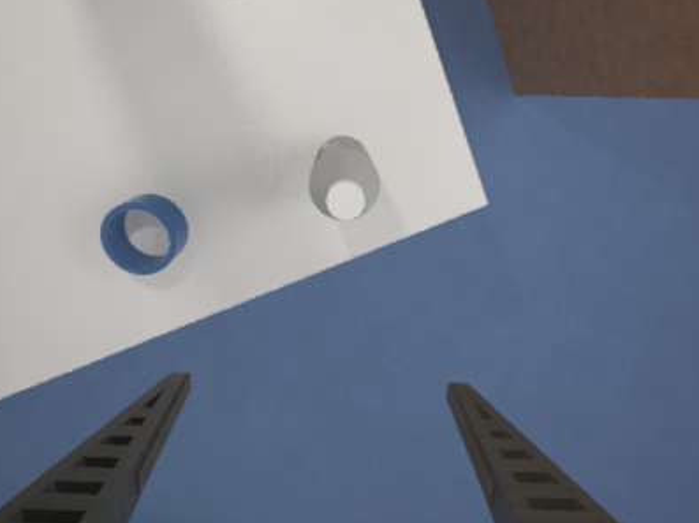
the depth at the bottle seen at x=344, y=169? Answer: Roughly 38.4 cm from the viewpoint.
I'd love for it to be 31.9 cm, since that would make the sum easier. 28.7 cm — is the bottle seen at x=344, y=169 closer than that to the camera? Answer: No.
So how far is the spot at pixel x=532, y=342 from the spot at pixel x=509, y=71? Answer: It's about 87.8 cm.
